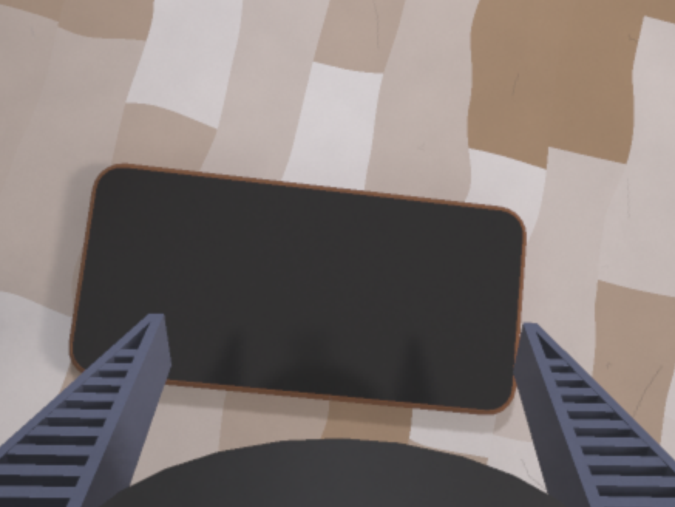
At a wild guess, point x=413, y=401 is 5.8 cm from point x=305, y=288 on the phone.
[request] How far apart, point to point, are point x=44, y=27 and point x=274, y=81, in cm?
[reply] The 3D distance between point x=44, y=27 and point x=274, y=81 comes to 8.8 cm.
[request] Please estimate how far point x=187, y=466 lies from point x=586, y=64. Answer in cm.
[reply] Measured point to point, point x=187, y=466 and point x=586, y=64 are 24.1 cm apart.
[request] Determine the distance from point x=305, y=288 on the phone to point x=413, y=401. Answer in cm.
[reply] As the crow flies, point x=305, y=288 on the phone to point x=413, y=401 is 5.5 cm.
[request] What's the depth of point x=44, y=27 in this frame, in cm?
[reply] The range from the camera to point x=44, y=27 is 25.8 cm.
